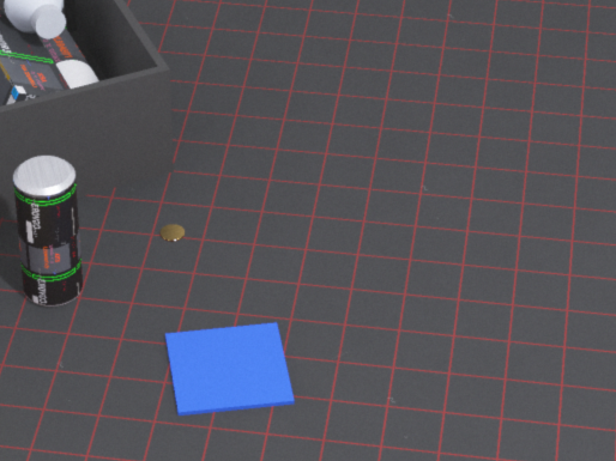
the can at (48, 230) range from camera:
1.96 m
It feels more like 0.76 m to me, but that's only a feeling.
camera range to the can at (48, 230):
1.96 m
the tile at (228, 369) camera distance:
1.96 m
